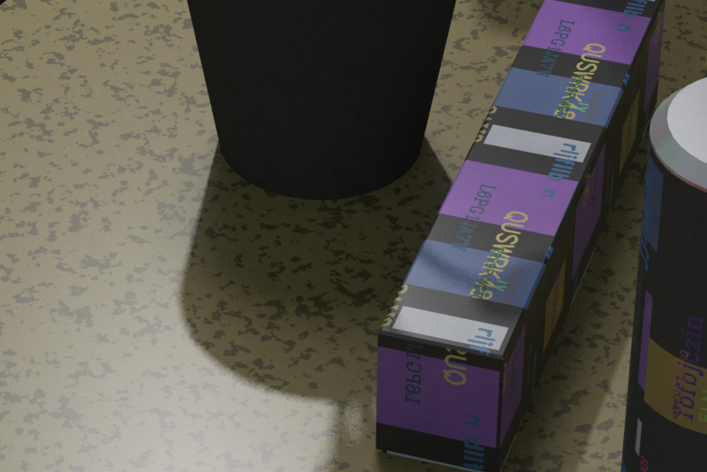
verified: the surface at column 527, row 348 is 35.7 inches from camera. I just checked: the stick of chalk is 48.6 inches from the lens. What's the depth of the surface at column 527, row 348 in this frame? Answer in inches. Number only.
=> 35.7
